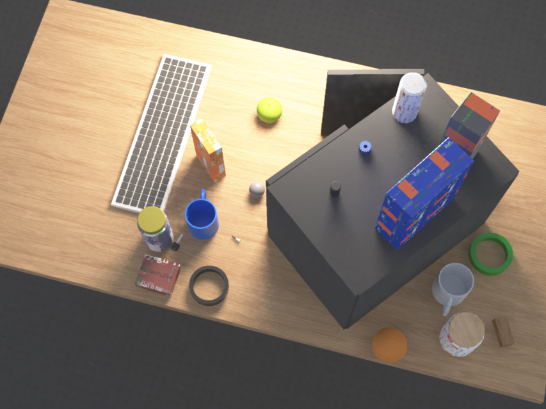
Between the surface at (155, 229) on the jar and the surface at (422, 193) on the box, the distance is 0.67 m.
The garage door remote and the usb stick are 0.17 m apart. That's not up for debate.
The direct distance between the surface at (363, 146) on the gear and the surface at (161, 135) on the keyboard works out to 0.6 m.
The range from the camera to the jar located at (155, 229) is 1.98 m.
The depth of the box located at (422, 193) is 1.6 m.
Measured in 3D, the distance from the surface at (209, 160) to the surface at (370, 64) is 1.29 m.
